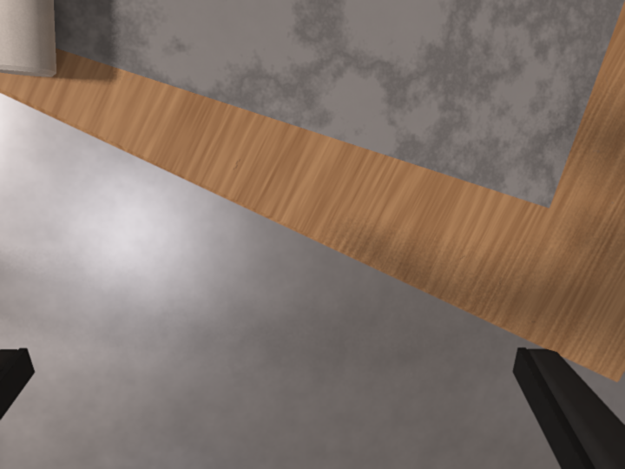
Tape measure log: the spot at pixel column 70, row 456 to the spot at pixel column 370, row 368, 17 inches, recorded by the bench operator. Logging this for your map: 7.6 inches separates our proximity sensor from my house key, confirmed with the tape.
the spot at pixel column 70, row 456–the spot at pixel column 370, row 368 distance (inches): 17
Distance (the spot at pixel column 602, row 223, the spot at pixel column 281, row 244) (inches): 18.8
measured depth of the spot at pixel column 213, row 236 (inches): 26.2
